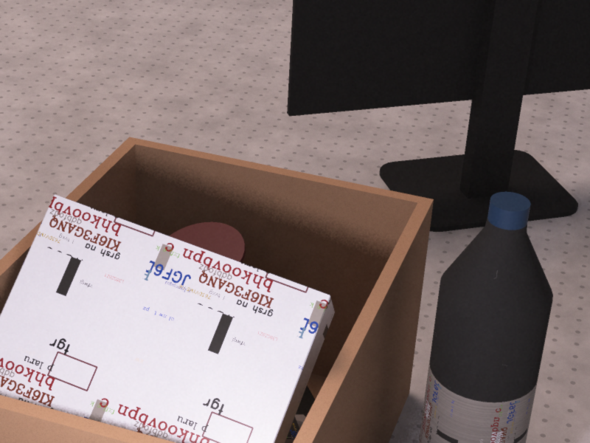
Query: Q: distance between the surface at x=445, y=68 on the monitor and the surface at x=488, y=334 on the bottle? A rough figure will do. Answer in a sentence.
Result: As the crow flies, the surface at x=445, y=68 on the monitor to the surface at x=488, y=334 on the bottle is 0.6 m.
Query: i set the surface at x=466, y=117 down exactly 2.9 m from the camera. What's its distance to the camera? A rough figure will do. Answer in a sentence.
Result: The distance from the camera to the surface at x=466, y=117 is 2.9 m.
